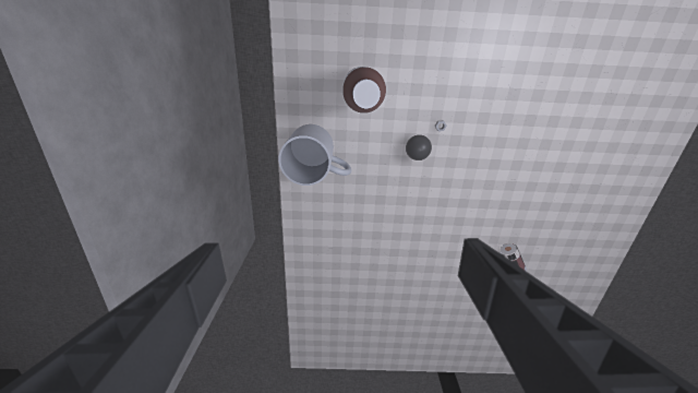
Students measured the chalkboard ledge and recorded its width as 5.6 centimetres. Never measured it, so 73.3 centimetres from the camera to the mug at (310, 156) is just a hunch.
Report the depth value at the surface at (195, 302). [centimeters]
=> The camera sees the surface at (195, 302) at a depth of 8.9 centimetres.
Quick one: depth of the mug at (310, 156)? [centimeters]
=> The camera depth at the mug at (310, 156) is 50.3 centimetres.
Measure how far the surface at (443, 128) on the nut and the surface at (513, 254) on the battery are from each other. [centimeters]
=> Measured point to point, the surface at (443, 128) on the nut and the surface at (513, 254) on the battery are 29 centimetres apart.
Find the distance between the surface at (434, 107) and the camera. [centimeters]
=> The surface at (434, 107) has a depth from the camera of 47.3 centimetres.
